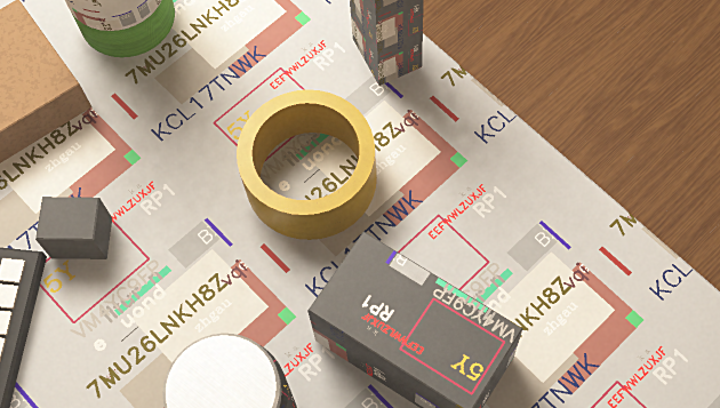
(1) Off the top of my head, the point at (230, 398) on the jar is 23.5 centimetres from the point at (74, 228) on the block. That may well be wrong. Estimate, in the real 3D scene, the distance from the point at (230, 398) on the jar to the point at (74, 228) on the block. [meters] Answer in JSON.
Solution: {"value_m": 0.2}
